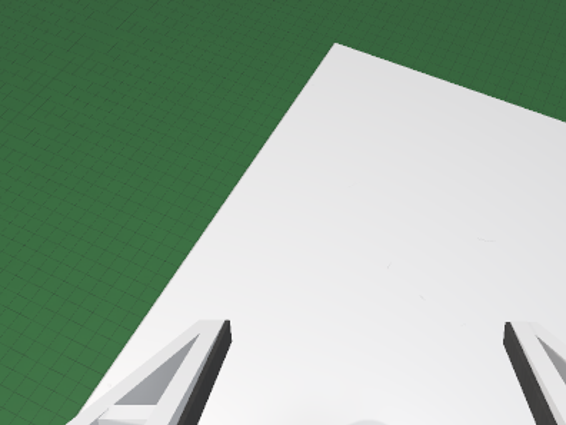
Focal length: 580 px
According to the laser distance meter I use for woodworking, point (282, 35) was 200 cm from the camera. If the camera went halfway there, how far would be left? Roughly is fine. 100 cm
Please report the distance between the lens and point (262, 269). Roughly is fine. 54 cm
